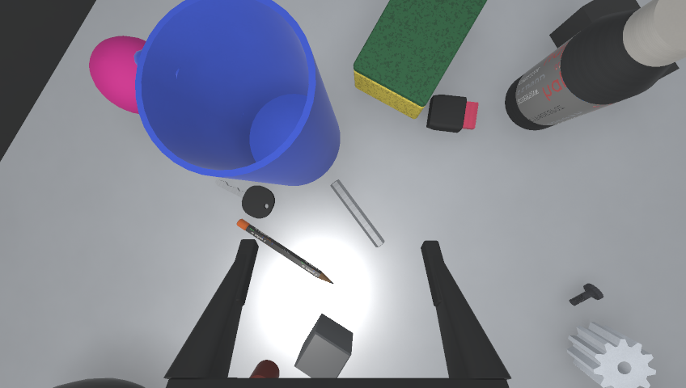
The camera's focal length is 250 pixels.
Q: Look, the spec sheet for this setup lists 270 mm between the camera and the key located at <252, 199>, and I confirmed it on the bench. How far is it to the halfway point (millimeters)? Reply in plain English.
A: That comes to 135 mm.
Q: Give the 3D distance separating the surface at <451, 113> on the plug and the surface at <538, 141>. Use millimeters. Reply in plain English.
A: As the crow flies, the surface at <451, 113> on the plug to the surface at <538, 141> is 93 mm.
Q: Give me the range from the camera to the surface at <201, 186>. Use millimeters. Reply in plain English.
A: The surface at <201, 186> has a depth from the camera of 279 mm.
